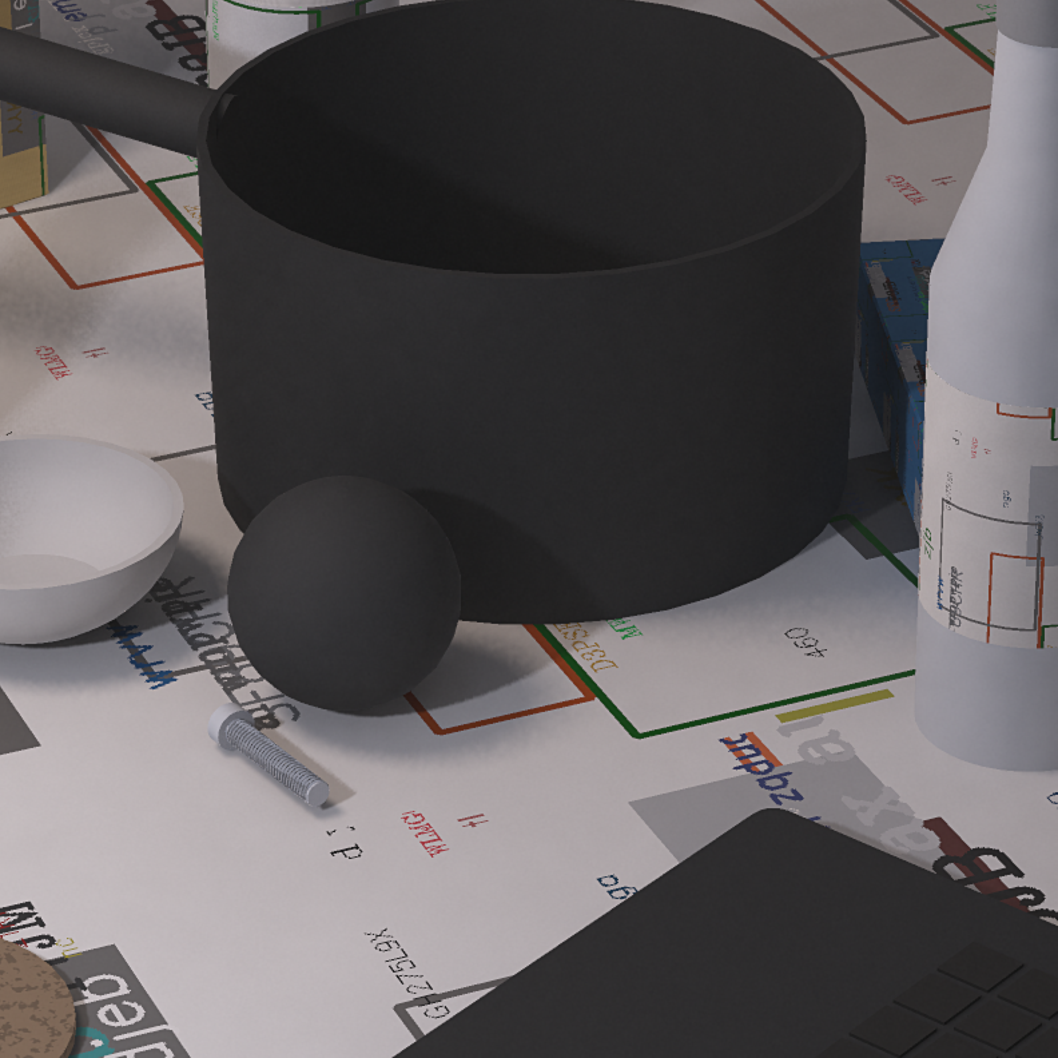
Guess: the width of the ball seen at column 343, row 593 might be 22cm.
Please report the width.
Approx. 7cm

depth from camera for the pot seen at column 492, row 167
Approx. 173cm

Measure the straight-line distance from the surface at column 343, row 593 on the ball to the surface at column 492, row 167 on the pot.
Approx. 26cm

